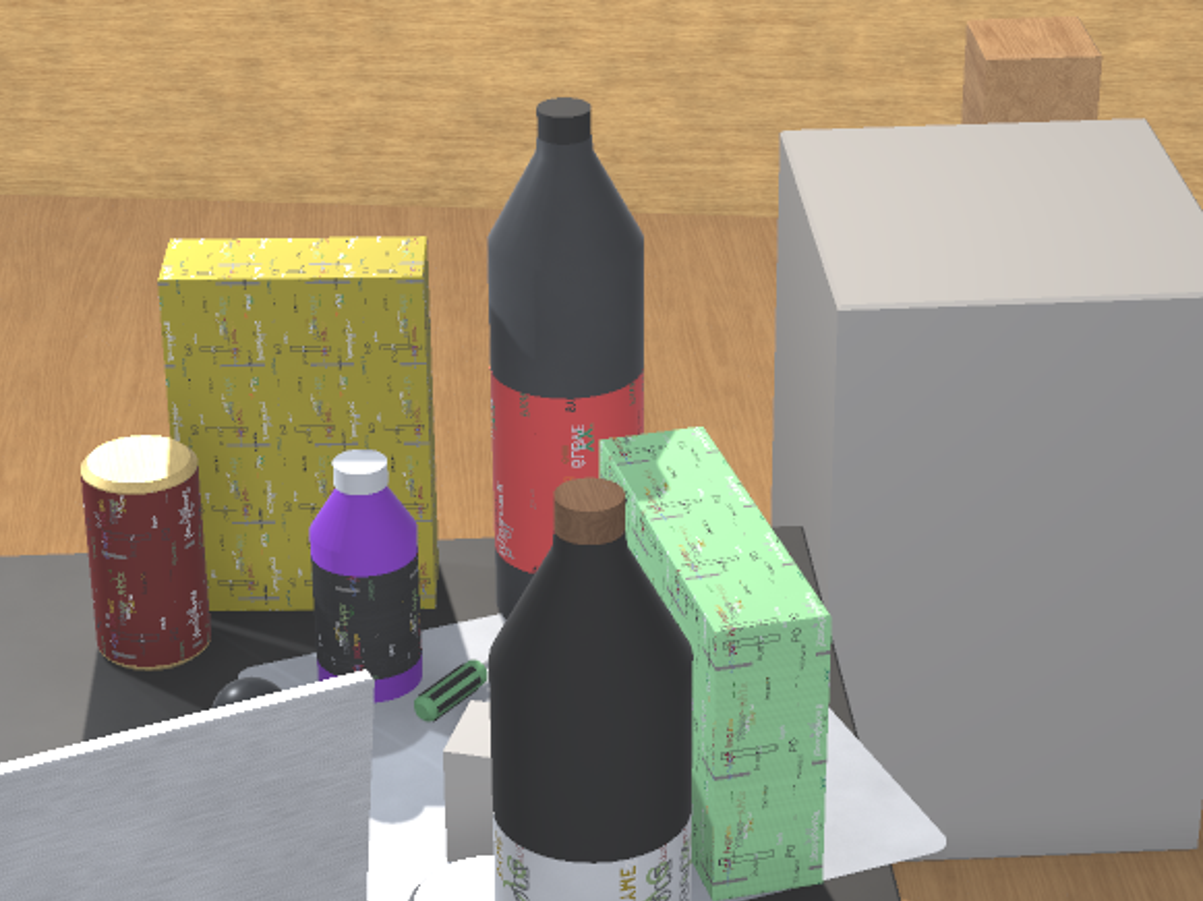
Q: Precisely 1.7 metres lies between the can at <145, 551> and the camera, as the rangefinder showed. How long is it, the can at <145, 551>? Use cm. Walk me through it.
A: Distance from the camera ≈ 170.0 cm (your figure)
Edges: (136, 435), (154, 669)
Size in pixels = sqrt((154 - 136)^2 + (669 - 435)^2) = 235 px
Focal length ≈ 3050 px
Real size = distance from the camera * size in pixels / focal length = 170.0 * 235 / 3050 = 13.1 cm
